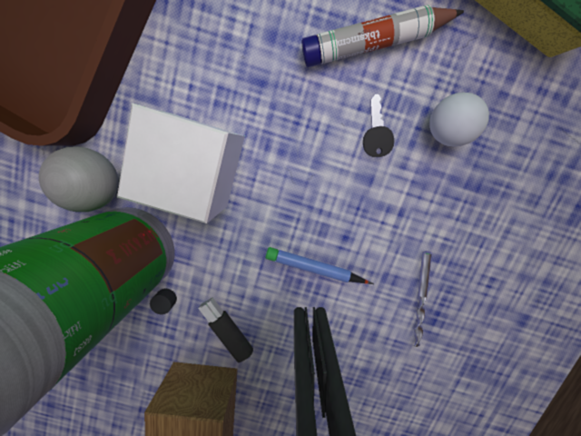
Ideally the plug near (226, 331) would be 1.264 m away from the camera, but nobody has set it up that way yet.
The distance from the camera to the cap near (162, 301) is 0.224 m.
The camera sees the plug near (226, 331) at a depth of 0.227 m.
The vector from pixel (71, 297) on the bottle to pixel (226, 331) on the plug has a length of 0.122 m.
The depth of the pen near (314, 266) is 0.217 m.
